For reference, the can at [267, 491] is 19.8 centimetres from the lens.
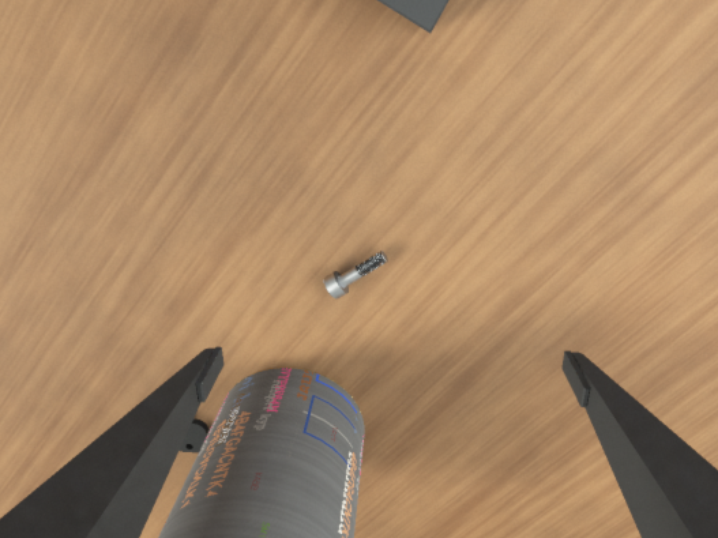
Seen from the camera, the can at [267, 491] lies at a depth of 19.8 centimetres.
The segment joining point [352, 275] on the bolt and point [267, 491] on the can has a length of 9.1 centimetres.
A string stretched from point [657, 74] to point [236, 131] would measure 16.7 centimetres.
